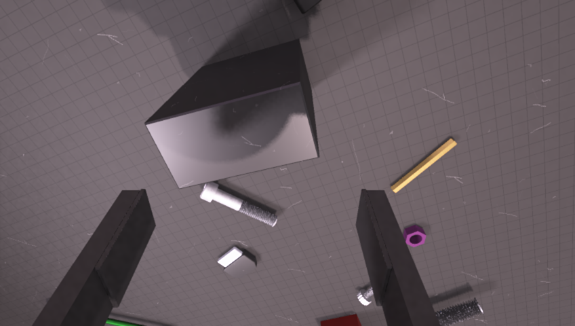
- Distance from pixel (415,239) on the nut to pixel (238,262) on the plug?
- Roughly 161 mm
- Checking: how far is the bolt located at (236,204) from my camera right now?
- Roughly 267 mm
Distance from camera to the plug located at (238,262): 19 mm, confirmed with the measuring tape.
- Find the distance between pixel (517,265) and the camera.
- Roughly 309 mm
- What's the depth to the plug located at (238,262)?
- I think there's been a mix-up: it looks like 305 mm, not 19 mm.
